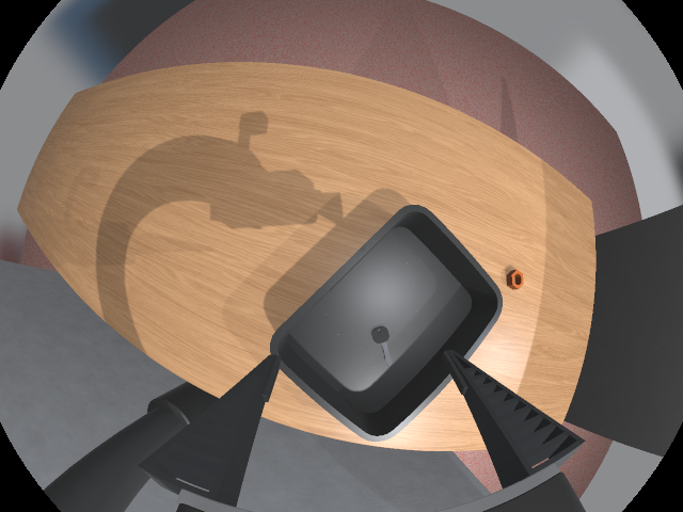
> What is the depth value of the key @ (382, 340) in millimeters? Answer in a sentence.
In camera coordinates, the key @ (382, 340) has a depth of 265 millimetres.
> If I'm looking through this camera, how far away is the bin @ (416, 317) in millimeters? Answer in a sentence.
The camera sees the bin @ (416, 317) at a depth of 275 millimetres.
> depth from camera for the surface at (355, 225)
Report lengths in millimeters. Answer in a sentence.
The surface at (355, 225) sits 294 millimetres from the camera.
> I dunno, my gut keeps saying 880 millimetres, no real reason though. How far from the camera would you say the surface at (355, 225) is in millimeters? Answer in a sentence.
The z-distance from the camera to the surface at (355, 225) is 294 millimetres.
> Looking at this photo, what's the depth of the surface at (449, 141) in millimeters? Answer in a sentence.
The camera is separated from the surface at (449, 141) by 328 millimetres.
